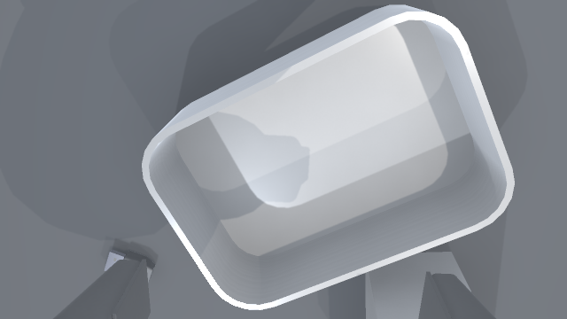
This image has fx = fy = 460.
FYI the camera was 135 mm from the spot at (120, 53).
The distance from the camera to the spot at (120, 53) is 135 mm.
